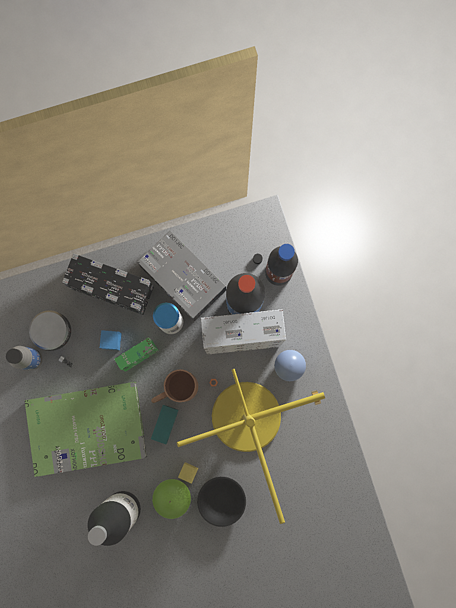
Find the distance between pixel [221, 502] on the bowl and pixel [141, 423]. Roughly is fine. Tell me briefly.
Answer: My estimate is 24 cm.
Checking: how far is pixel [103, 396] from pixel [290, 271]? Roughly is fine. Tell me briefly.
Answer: Close to 48 cm.
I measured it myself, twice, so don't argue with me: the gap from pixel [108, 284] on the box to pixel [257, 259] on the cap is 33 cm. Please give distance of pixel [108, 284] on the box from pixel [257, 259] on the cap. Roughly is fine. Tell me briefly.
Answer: It's 33 cm, as stated.
